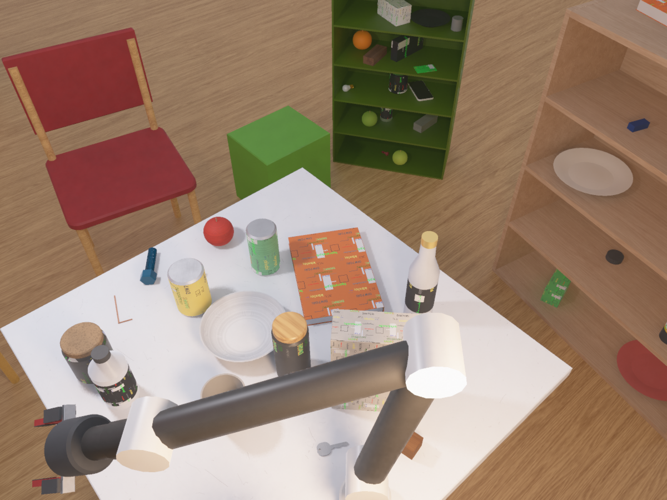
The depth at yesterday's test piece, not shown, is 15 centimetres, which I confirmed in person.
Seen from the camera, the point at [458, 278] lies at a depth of 231.6 centimetres.
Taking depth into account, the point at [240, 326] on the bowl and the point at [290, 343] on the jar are 22.6 centimetres apart.
